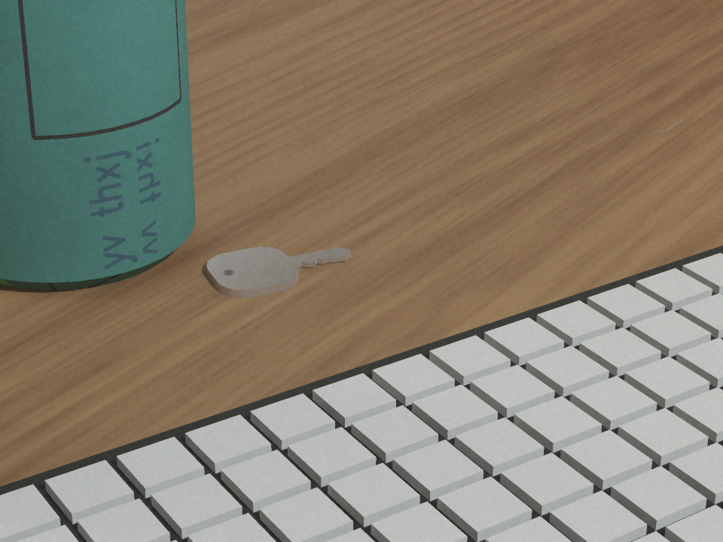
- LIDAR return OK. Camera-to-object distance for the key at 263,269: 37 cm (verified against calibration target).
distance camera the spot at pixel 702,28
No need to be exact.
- 53 cm
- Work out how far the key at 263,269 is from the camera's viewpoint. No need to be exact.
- 37 cm
